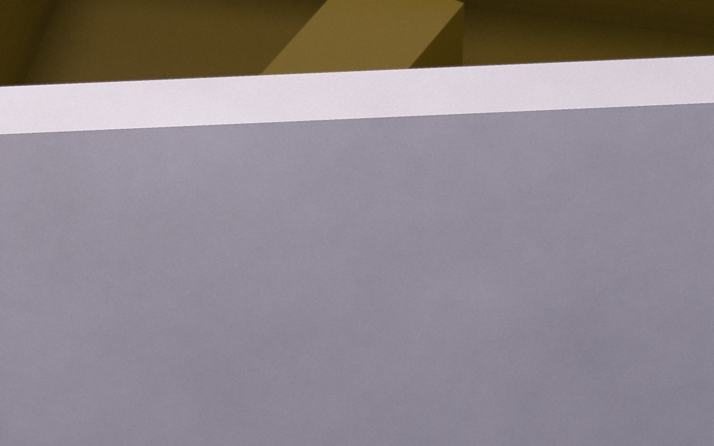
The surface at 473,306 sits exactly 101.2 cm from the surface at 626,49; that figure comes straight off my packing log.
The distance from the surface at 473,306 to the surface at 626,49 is 101.2 cm.
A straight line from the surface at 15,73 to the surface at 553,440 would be 95.6 cm long.
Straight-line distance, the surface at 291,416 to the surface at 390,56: 86.3 cm.
